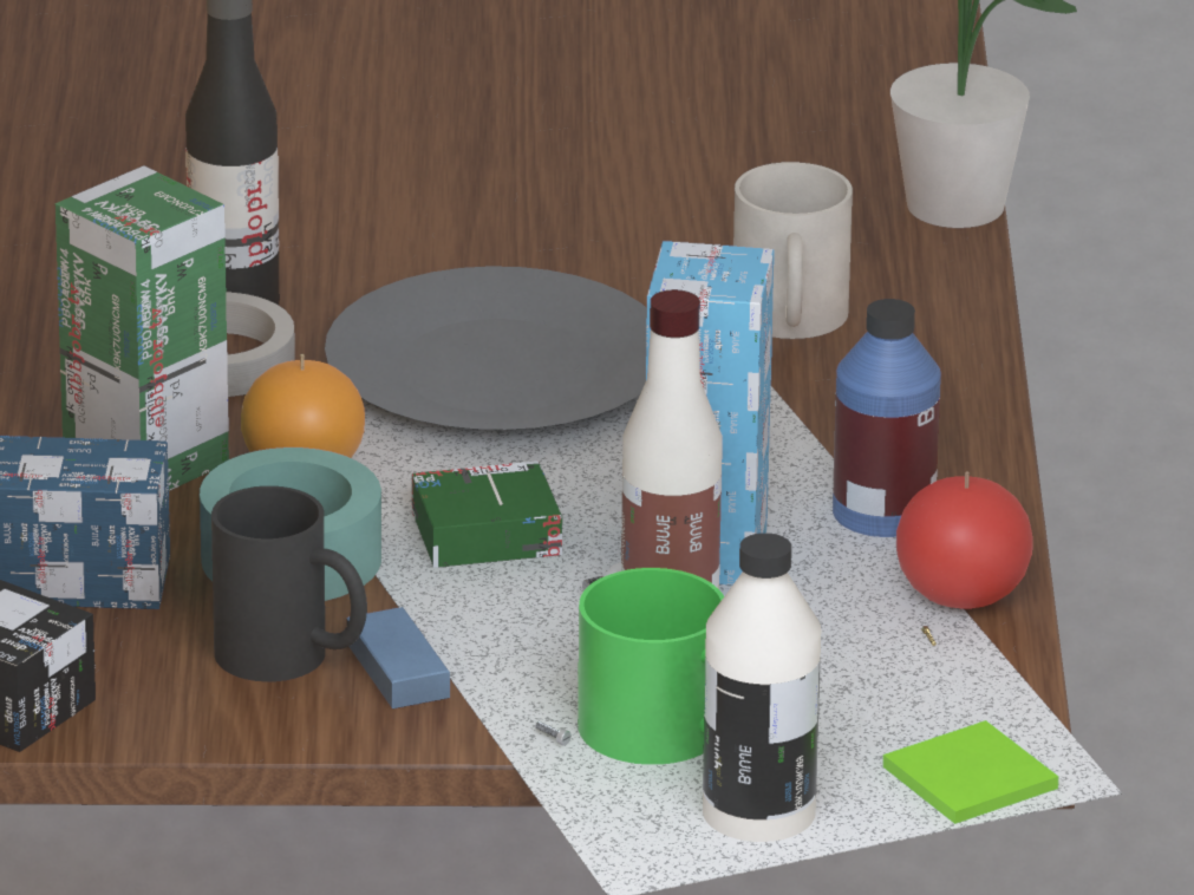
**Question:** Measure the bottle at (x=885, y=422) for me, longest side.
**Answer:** about 15 centimeters

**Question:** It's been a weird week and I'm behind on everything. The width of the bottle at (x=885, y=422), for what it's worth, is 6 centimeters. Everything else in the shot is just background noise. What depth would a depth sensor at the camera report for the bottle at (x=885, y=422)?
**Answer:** about 401 centimeters

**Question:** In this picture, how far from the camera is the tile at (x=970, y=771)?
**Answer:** about 381 centimeters

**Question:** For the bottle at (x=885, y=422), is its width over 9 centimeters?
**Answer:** no

